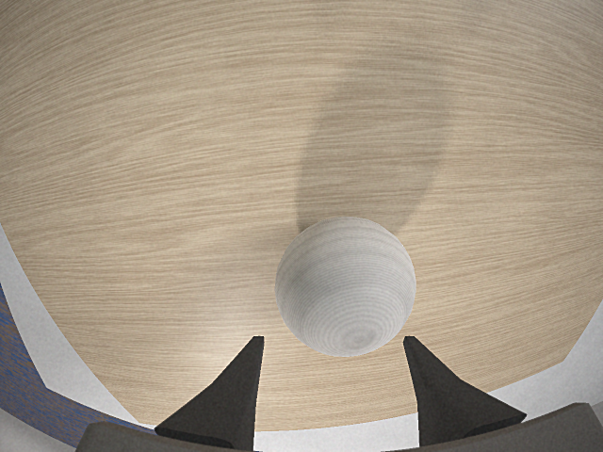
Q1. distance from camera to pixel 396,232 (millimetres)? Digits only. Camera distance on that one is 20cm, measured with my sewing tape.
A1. 200

